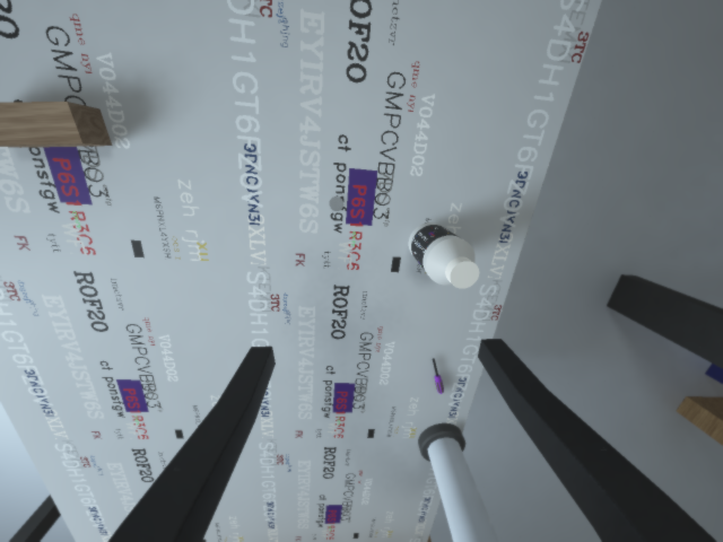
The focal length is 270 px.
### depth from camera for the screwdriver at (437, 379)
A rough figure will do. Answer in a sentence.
Measured from the camera, the screwdriver at (437, 379) is 46 centimeters away.

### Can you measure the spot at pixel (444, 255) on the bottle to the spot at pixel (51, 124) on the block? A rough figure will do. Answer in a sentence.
From the spot at pixel (444, 255) on the bottle to the spot at pixel (51, 124) on the block it is 42 centimeters.

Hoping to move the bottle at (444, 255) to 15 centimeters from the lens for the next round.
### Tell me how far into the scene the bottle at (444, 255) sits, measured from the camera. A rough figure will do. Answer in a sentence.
The bottle at (444, 255) has a depth from the camera of 28 centimeters.

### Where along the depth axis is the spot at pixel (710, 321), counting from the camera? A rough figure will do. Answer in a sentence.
The scene depth at the spot at pixel (710, 321) is 97 centimeters.

